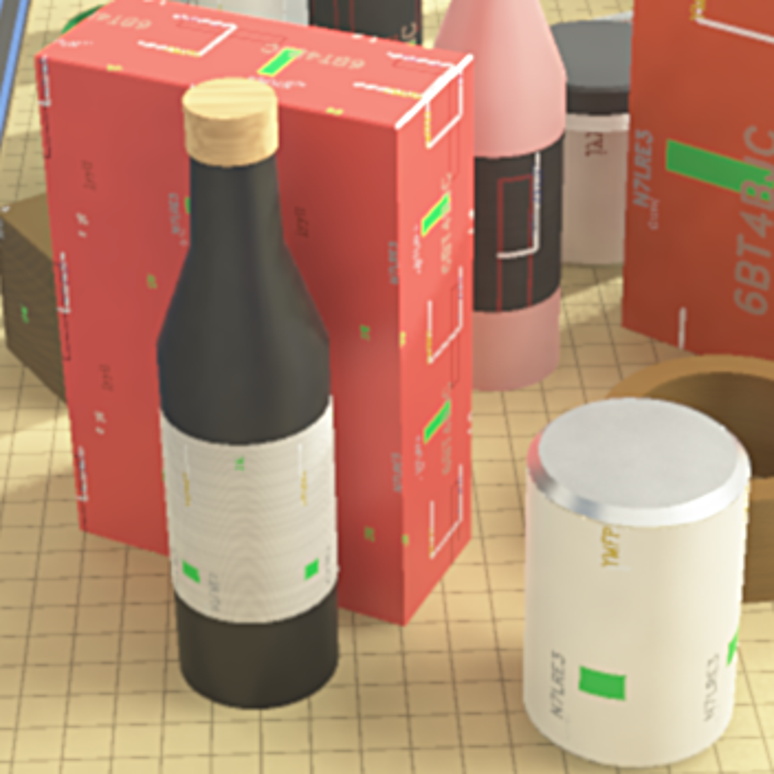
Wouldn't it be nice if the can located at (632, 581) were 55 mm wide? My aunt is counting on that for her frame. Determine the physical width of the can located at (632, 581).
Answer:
Around 71 mm, I'd say.
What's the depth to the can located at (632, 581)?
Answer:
Approximately 781 mm.
